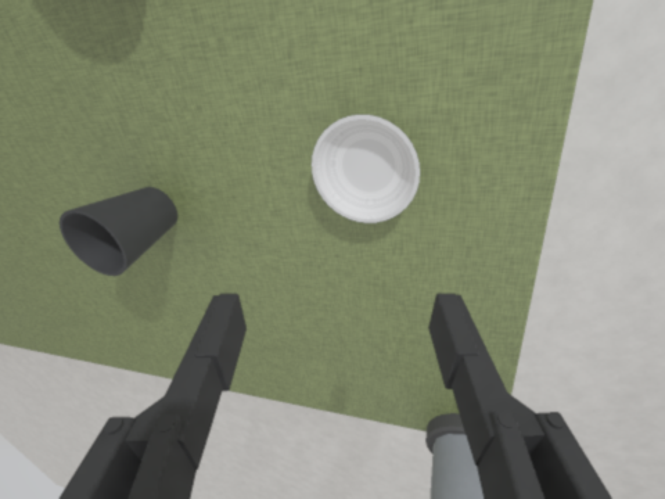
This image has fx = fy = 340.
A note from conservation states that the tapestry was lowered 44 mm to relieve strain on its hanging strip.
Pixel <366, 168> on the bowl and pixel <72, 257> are 445 mm apart.
